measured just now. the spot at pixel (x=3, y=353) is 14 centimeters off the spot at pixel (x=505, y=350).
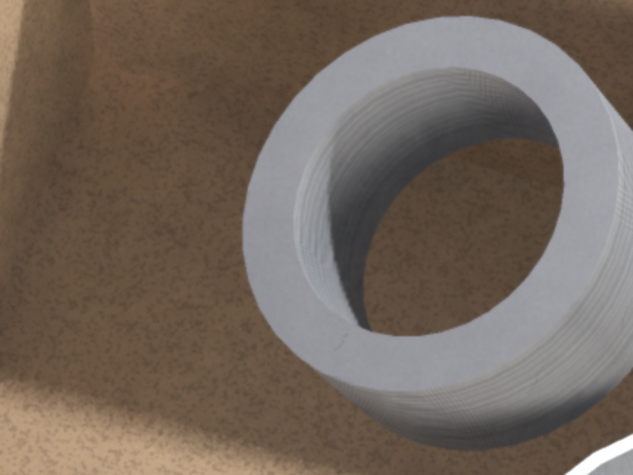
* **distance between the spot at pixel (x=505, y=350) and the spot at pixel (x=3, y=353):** 14 centimeters
